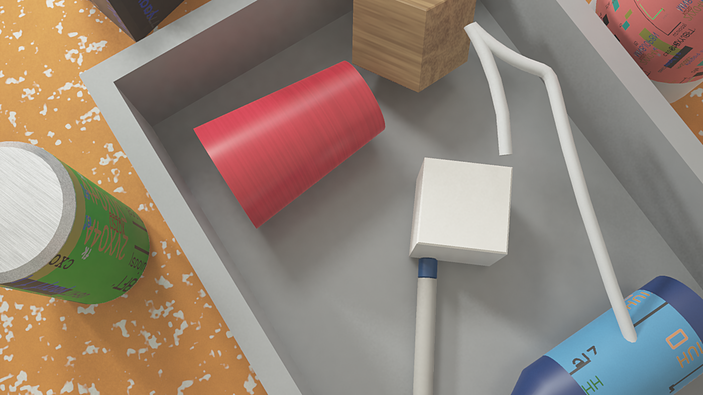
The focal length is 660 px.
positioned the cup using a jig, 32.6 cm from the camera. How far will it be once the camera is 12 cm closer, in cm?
20.6
